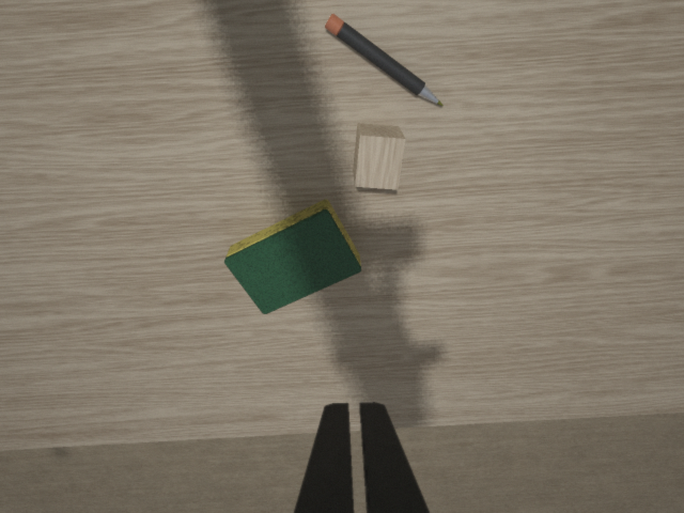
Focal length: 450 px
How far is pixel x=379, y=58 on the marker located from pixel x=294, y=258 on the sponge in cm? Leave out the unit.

18.1

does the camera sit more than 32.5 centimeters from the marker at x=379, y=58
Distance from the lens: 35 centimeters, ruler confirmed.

Yes.

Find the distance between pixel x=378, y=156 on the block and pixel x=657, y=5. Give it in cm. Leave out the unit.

24

